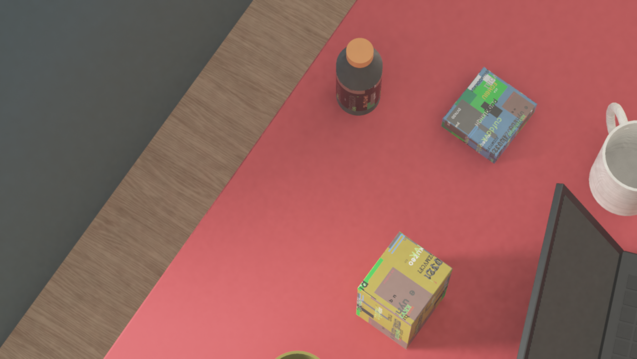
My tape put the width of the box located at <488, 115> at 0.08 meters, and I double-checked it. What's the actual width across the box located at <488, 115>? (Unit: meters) 0.08 meters
